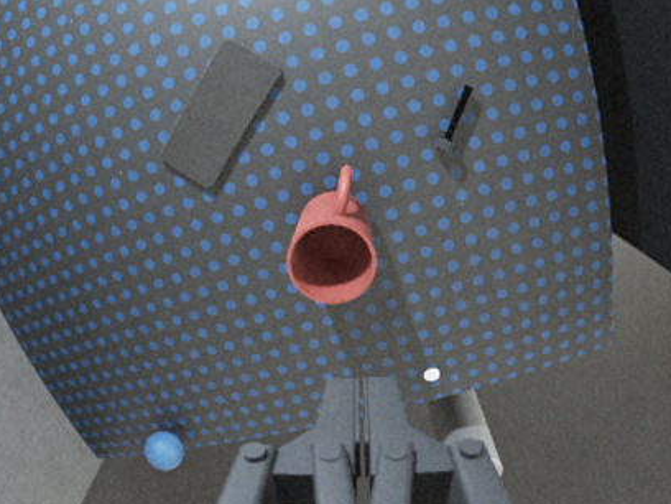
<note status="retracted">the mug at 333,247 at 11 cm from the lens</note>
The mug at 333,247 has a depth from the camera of 46 cm.
